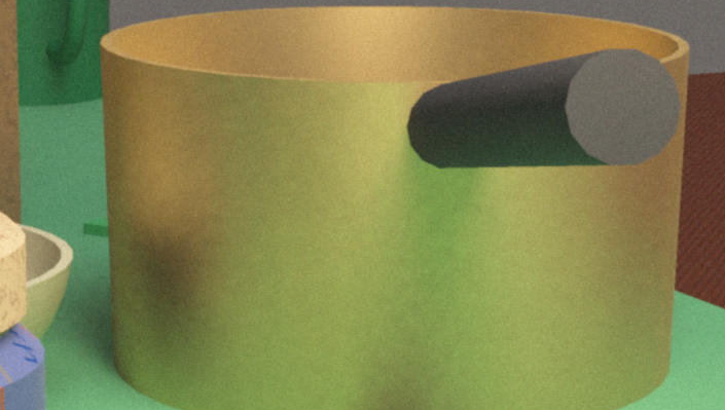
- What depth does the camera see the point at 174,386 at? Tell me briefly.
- Measured from the camera, the point at 174,386 is 63.4 centimeters away.
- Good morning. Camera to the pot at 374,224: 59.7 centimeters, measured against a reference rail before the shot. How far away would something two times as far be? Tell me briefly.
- Going by the figure you gave, it's 119.4 centimeters.
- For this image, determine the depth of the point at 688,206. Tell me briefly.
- Relative to the camera, the point at 688,206 sits at a depth of 464.2 centimeters.
